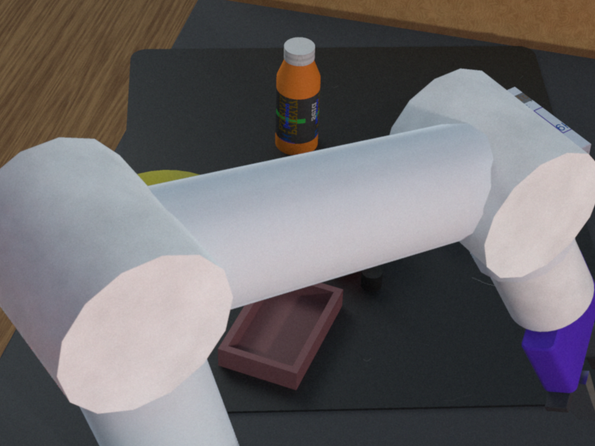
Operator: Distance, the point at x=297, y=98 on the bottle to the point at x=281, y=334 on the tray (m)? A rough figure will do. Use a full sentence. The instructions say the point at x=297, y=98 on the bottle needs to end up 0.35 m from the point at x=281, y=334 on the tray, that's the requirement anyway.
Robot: From the point at x=297, y=98 on the bottle to the point at x=281, y=334 on the tray it is 0.26 m.
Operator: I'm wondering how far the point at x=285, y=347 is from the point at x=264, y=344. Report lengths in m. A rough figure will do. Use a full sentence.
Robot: Between the point at x=264, y=344 and the point at x=285, y=347, the distance is 0.02 m.
